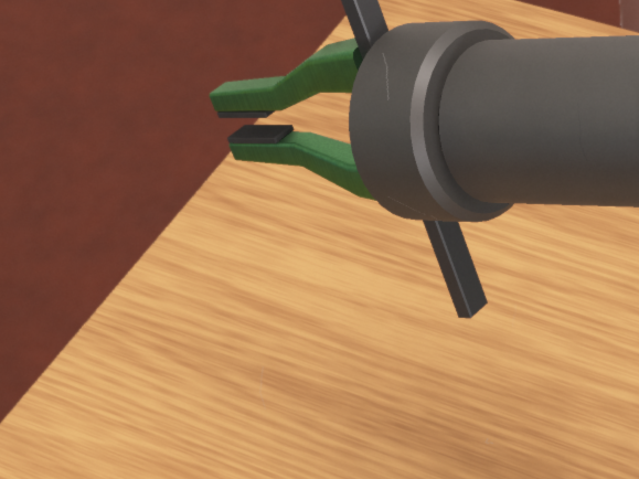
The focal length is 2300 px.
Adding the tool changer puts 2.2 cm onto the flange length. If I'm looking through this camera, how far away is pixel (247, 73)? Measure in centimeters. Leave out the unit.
239.1
